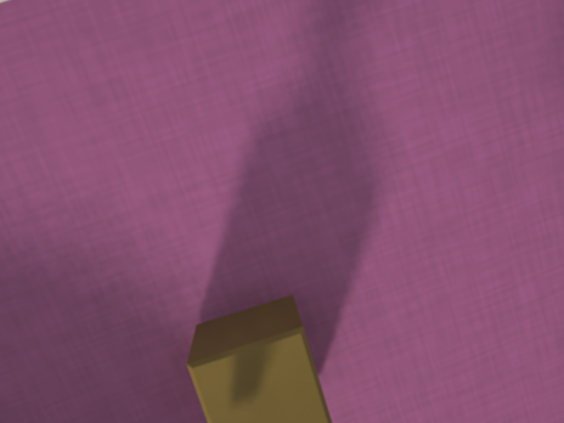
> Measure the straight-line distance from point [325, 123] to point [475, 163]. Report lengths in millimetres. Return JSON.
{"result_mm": 47}
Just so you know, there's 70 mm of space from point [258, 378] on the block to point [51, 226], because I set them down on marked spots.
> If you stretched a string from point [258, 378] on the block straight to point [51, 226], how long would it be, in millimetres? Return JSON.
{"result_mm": 70}
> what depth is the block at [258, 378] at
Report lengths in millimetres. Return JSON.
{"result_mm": 127}
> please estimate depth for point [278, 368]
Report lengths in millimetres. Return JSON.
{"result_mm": 127}
